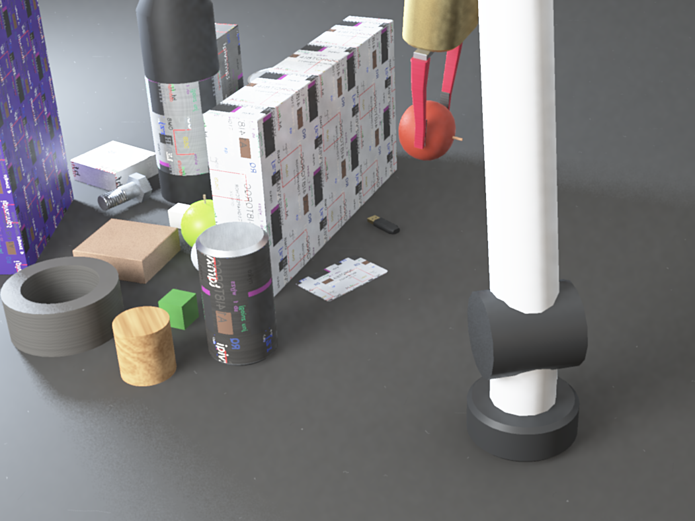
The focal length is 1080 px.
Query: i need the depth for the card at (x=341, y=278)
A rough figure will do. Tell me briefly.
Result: It's roughly 1.15 meters from the lens.
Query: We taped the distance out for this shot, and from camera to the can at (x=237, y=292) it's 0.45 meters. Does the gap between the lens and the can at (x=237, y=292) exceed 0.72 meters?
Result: no
